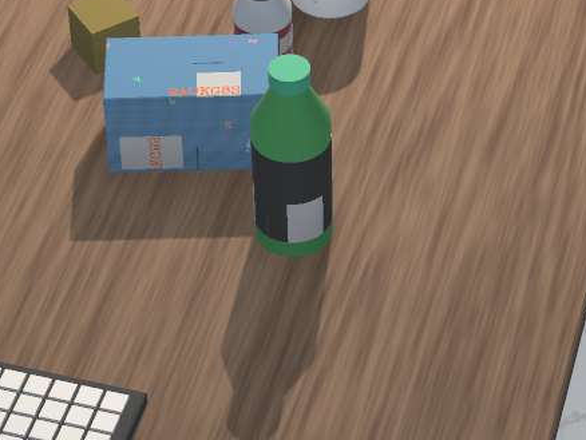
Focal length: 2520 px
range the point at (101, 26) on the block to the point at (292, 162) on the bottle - 0.27 m
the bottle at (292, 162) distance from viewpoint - 1.8 m
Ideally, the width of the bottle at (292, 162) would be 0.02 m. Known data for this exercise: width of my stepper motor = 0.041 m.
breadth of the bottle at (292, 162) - 0.06 m
